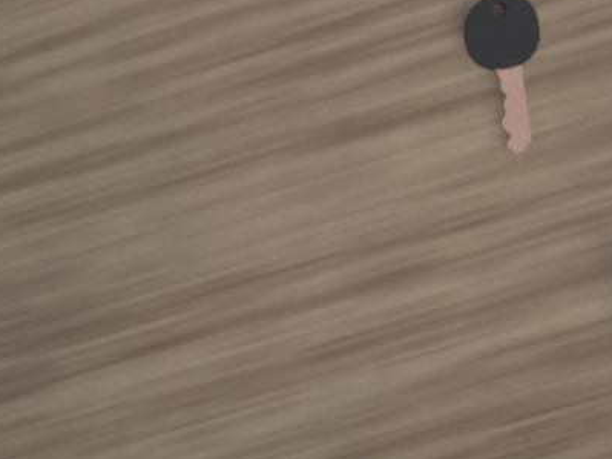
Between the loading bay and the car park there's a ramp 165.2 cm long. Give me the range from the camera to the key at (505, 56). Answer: 20.6 cm
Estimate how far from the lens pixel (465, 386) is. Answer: 22.5 cm
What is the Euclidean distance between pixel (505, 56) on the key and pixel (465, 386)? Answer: 10.3 cm
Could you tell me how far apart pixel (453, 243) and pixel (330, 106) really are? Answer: 5.7 cm
